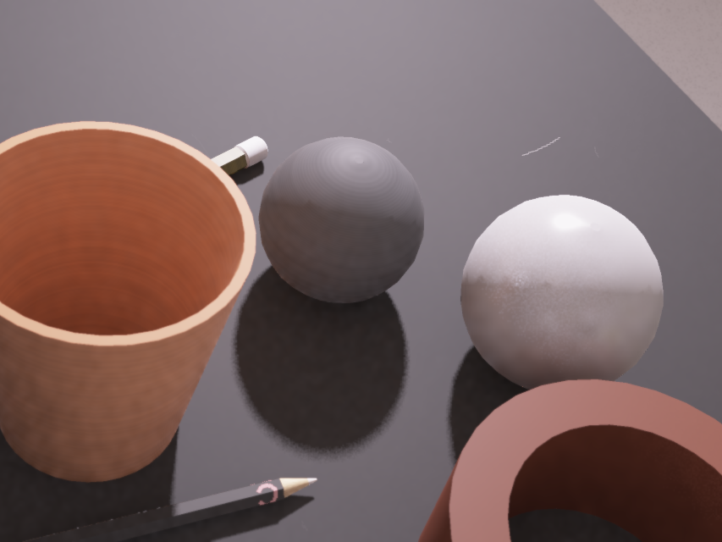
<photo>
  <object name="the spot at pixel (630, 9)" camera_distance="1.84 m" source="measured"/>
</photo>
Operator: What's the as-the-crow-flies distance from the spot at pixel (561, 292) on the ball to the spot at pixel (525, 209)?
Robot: It comes to 0.03 m.
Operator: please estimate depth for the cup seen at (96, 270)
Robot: Depth: 0.322 m.
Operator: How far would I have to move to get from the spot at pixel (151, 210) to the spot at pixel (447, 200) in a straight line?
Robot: Straight line: 0.13 m.
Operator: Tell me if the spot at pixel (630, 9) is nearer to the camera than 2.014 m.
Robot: yes
